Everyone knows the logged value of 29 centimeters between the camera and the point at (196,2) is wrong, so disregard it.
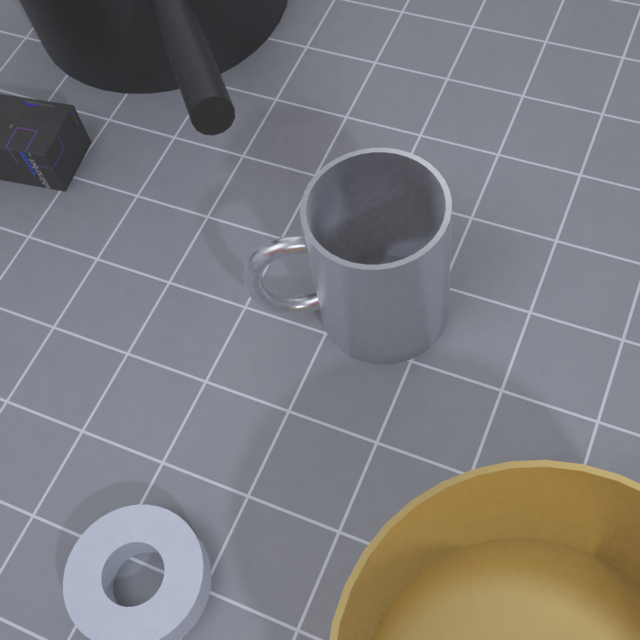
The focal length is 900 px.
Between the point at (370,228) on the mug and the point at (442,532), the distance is 18.4 centimeters.
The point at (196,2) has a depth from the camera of 58.1 centimeters.
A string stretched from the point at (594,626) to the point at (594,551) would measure 3.5 centimeters.
